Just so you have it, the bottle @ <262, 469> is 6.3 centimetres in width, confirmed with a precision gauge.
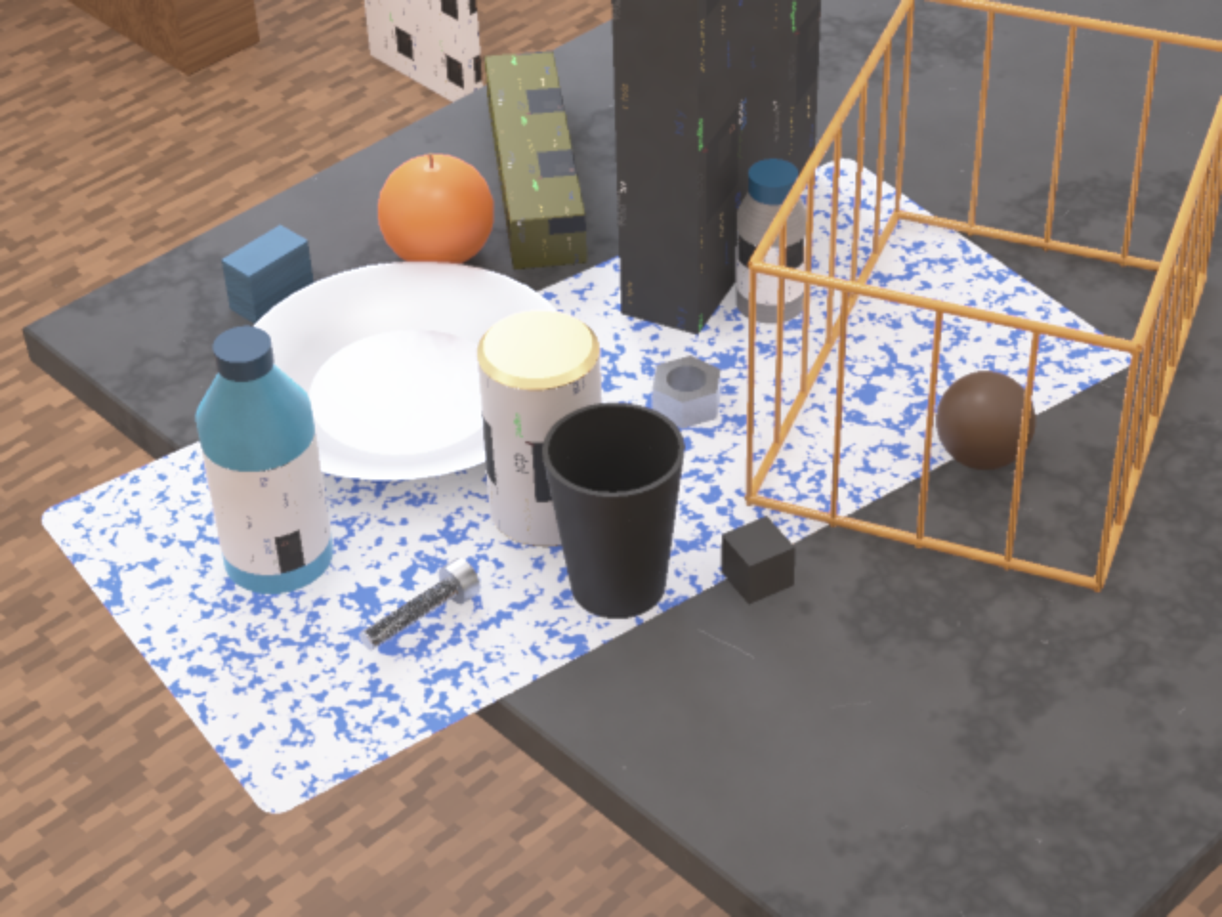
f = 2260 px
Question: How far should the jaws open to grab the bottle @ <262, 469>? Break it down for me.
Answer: True size = 6.3 cm (as stated)
Answer: 6.3 cm
